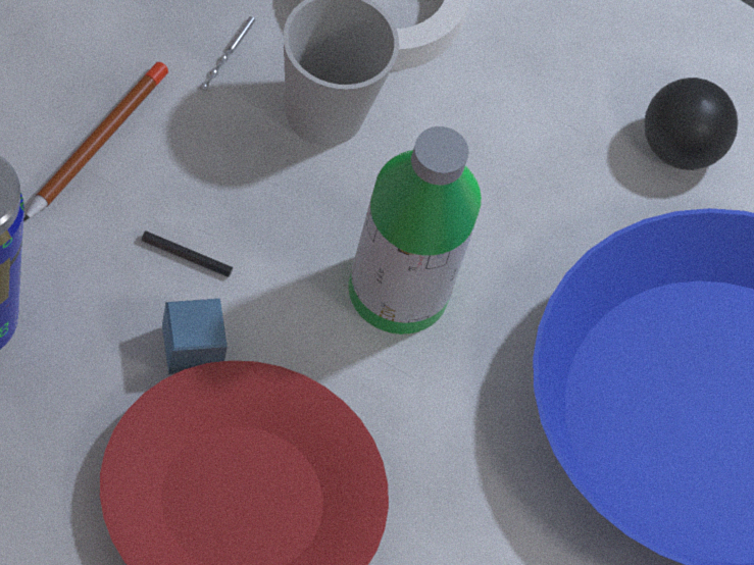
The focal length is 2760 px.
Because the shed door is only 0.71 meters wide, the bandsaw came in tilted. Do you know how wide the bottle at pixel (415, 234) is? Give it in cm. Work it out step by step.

Depth ≈ 156.2 cm
Endpoints: (367, 215), (468, 244)
Span in the image = √((468 − 367)² + (244 − 215)²) = 105 px
Physical span = depth × span in the image / focal length = 156.2 × 105 / 2760 = 5.9 cm
